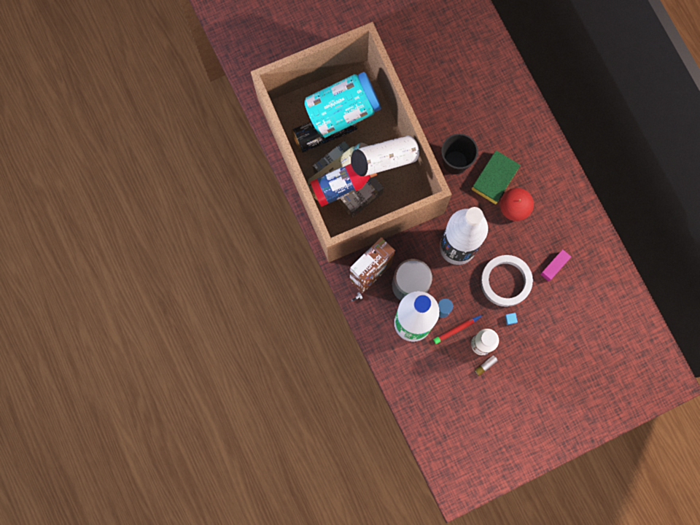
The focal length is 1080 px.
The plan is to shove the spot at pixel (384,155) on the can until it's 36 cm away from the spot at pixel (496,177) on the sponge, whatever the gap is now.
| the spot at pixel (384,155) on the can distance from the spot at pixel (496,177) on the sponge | 29 cm |
